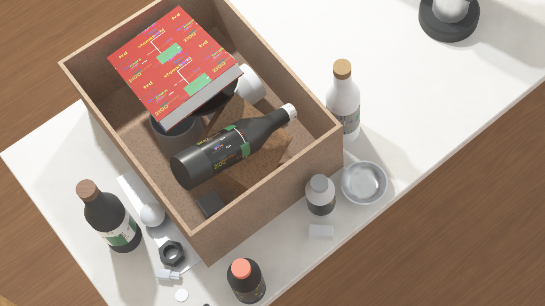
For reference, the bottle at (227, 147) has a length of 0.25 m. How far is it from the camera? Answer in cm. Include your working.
Real size ≈ 25.0 cm (given)
Edges: (174, 177), (296, 110)
Size in the image = √((296 − 174)² + (177 − 110)²) = 139 px
Focal length ≈ 810 px
Depth = focal length × real size / size in the image = 810 × 25.0 / 139 = 145.7 cm
